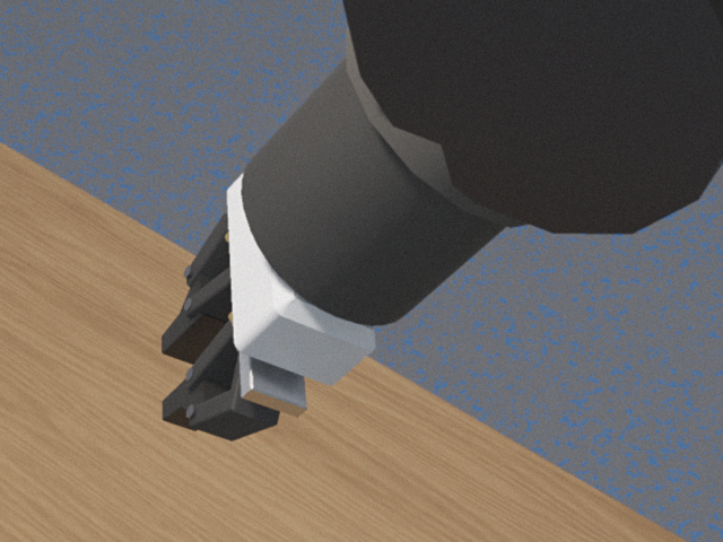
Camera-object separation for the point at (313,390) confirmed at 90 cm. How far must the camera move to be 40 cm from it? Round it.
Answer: 50 cm
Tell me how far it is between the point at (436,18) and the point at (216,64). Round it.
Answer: 216 cm
